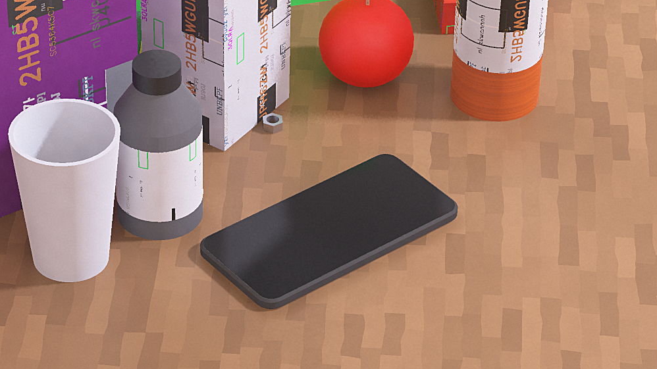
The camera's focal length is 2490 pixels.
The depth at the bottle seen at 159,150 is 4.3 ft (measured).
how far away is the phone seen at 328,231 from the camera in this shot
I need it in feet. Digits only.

4.4

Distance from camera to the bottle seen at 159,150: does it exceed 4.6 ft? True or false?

false

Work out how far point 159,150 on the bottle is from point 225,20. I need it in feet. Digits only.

0.3

